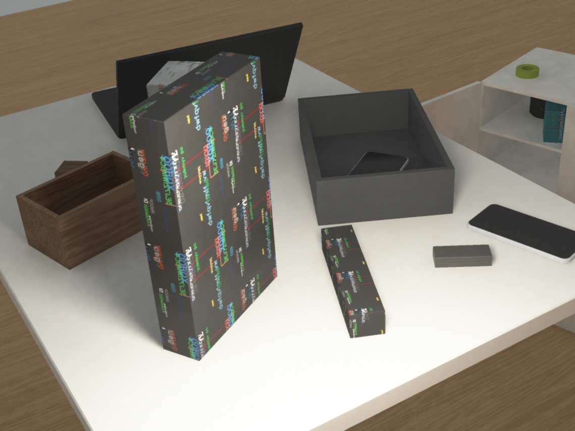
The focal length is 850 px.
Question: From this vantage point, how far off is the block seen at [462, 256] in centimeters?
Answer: 113.1 cm.

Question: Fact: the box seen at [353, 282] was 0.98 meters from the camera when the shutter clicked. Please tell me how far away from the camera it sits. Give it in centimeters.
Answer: 98 cm.

